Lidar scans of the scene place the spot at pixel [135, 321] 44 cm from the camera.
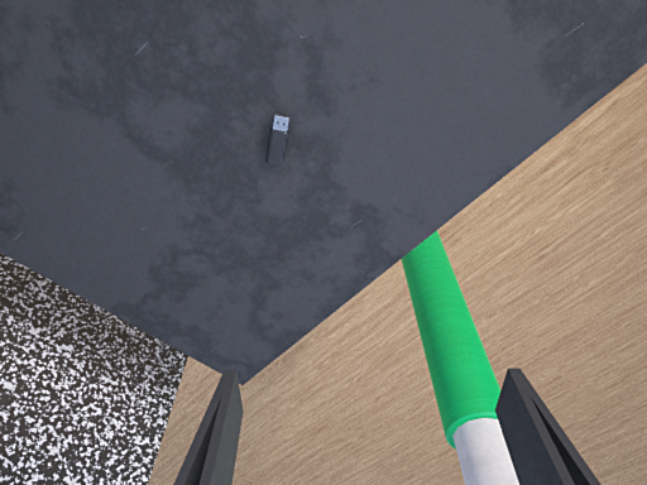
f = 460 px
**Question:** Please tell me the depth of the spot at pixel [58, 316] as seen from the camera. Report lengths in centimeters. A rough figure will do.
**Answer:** 61 cm

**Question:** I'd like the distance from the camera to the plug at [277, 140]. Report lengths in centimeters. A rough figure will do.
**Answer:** 33 cm

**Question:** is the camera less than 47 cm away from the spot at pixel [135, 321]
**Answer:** yes

